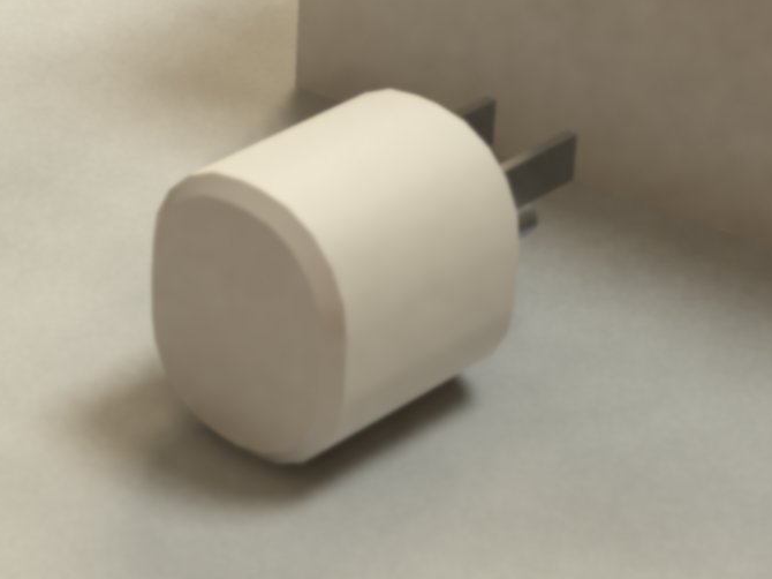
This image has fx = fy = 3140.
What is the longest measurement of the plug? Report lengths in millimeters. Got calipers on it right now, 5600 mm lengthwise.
That 5600 mm doesn't fit this picture. I'd estimate 58 mm.
